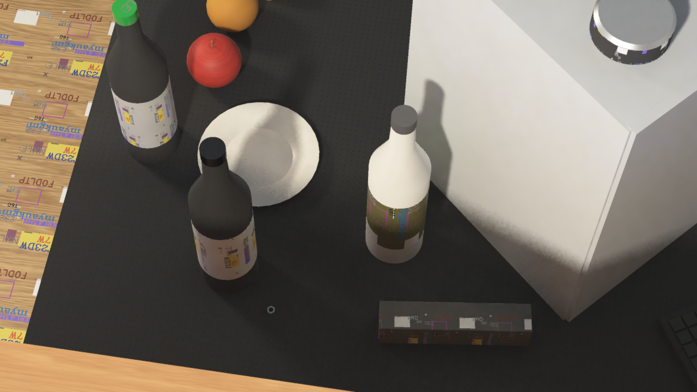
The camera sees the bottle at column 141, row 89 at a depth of 175 cm.
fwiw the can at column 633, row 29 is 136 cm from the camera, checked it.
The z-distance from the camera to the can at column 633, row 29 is 136 cm.
